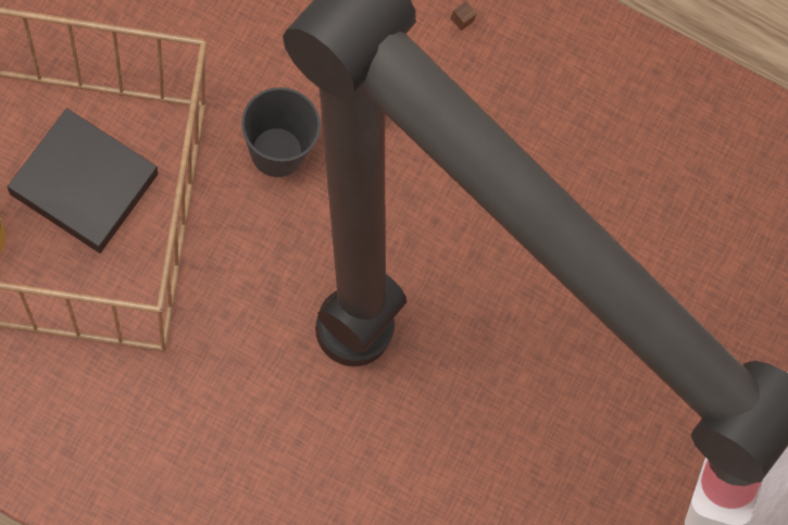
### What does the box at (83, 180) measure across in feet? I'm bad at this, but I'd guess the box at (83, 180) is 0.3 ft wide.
0.4 ft

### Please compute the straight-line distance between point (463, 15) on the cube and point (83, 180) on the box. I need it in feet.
1.6 ft

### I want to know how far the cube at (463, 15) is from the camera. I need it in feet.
5.3 ft

